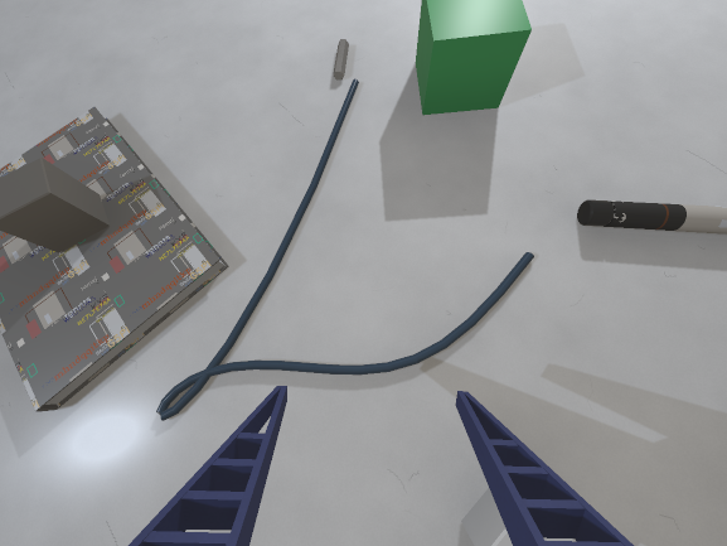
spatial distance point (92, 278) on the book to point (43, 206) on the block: 4.5 cm
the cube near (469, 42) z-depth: 16.9 cm
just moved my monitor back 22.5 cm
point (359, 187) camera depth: 20 cm
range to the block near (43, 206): 15.6 cm
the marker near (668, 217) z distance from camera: 16.8 cm
